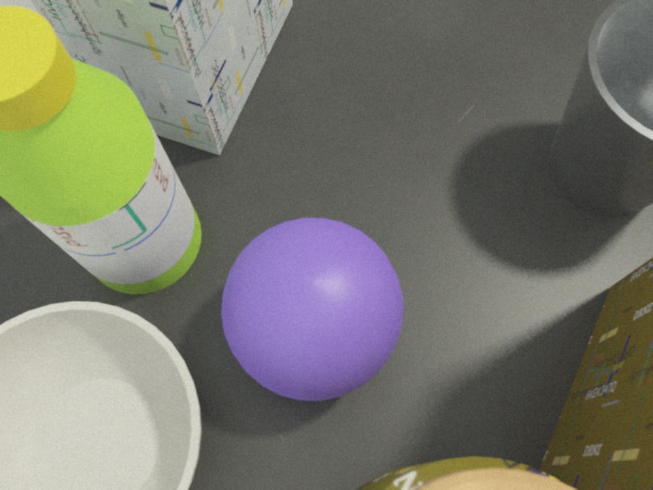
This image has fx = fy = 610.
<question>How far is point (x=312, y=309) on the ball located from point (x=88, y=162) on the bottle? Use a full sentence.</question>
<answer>The segment joining point (x=312, y=309) on the ball and point (x=88, y=162) on the bottle has a length of 8 cm.</answer>
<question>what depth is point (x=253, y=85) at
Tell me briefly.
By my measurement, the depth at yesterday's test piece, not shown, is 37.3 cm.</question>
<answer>In camera coordinates, point (x=253, y=85) has a depth of 30 cm.</answer>
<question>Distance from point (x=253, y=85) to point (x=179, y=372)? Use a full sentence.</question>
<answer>The segment joining point (x=179, y=372) and point (x=253, y=85) has a length of 14.9 cm.</answer>
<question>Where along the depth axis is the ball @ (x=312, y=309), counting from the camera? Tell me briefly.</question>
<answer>Measured from the camera, the ball @ (x=312, y=309) is 19.2 cm away.</answer>
